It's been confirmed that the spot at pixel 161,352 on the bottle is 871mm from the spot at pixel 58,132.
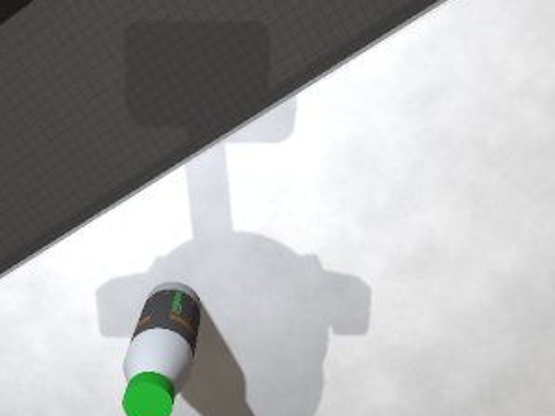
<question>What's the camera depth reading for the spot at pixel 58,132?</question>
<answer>1147mm</answer>
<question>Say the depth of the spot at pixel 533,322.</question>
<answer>503mm</answer>
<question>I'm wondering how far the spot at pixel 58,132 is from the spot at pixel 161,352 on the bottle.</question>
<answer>871mm</answer>
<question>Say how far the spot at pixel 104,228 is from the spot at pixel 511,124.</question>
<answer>306mm</answer>
